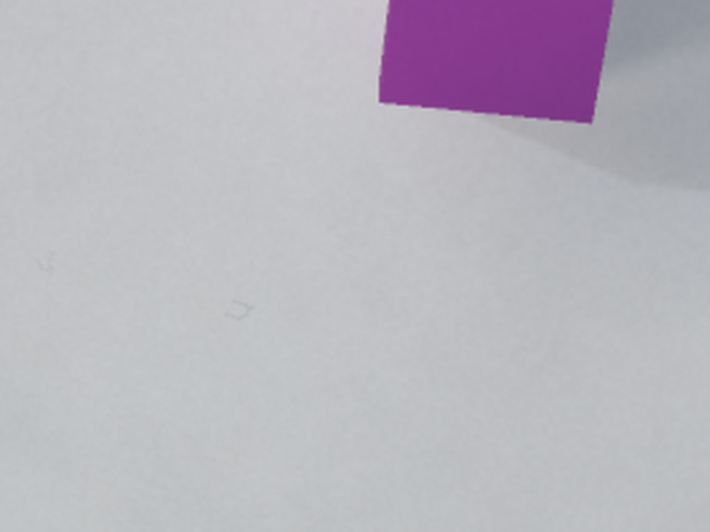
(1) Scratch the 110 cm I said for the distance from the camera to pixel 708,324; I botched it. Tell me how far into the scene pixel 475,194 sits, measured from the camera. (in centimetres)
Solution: About 13.5 cm.
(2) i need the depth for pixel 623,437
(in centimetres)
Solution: About 14.2 cm.
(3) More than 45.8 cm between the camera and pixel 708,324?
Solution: No.
